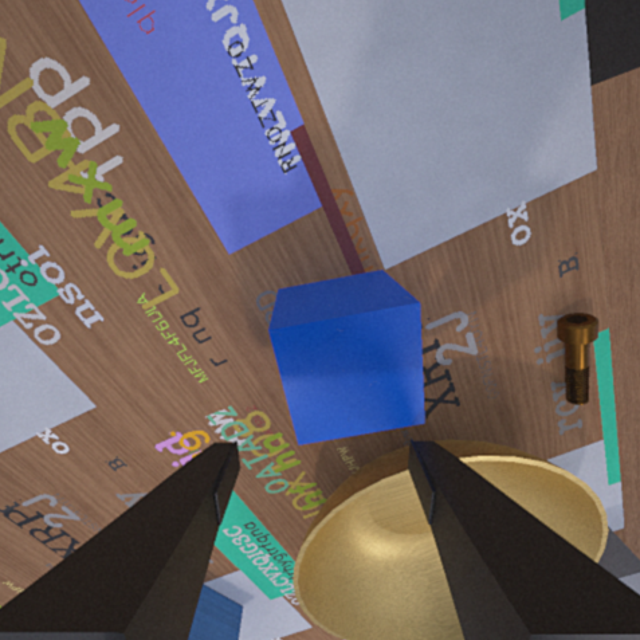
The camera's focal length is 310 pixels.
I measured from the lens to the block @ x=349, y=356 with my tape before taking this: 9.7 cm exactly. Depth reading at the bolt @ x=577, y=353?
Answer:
14.3 cm
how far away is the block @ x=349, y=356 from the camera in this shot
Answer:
9.7 cm
